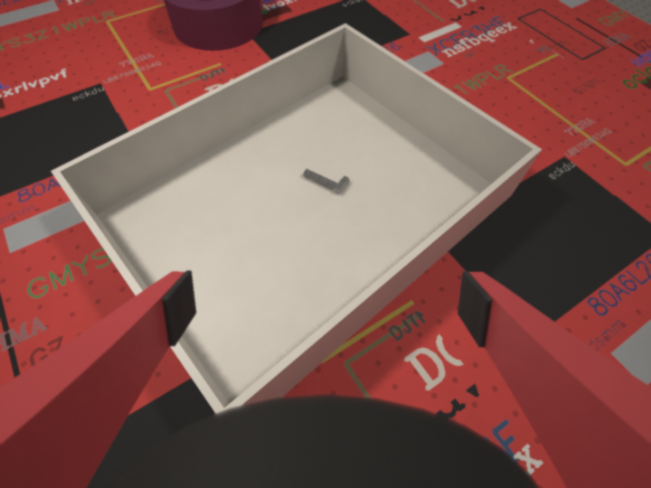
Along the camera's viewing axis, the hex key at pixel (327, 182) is 14 in out.
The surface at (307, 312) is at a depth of 11.8 in.
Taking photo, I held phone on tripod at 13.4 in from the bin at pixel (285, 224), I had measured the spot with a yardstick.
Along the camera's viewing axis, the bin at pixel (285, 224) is 13.4 in out.
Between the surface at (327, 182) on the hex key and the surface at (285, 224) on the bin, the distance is 2.2 in.
